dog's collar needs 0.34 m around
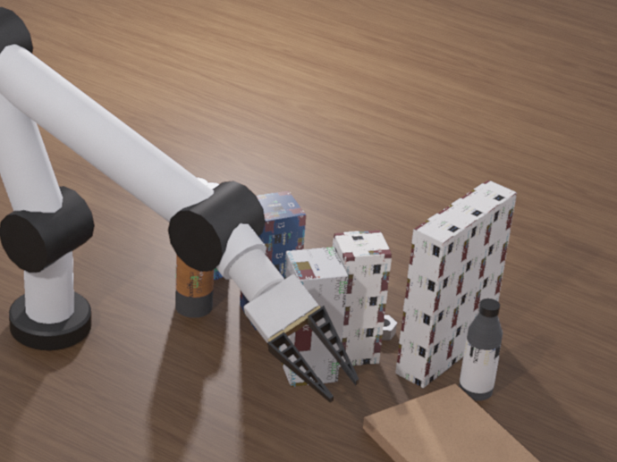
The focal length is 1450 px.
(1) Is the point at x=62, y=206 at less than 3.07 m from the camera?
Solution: Yes
